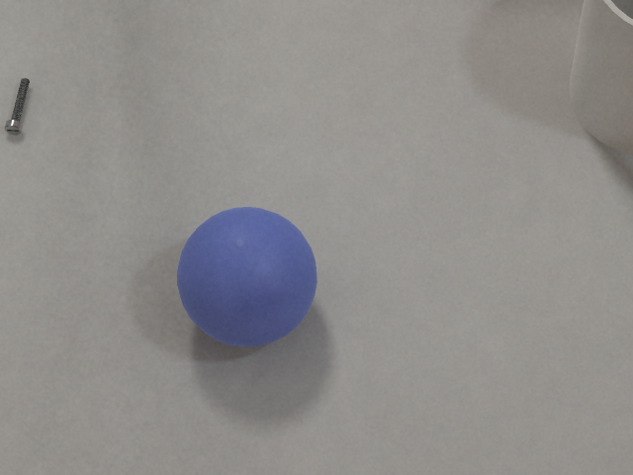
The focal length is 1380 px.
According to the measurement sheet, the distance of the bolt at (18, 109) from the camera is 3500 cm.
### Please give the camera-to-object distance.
About 74.5 cm, going by the photo. Is 3500 cm a typo?

